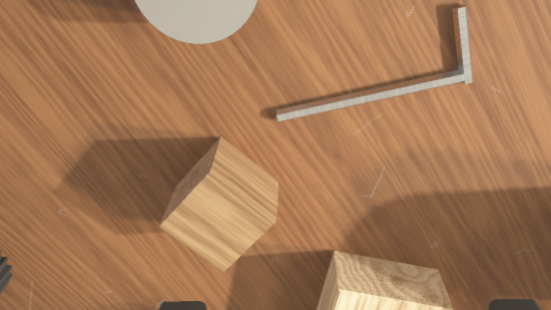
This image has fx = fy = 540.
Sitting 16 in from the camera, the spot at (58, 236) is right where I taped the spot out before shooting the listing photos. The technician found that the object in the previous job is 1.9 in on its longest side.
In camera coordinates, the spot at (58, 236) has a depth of 16 in.
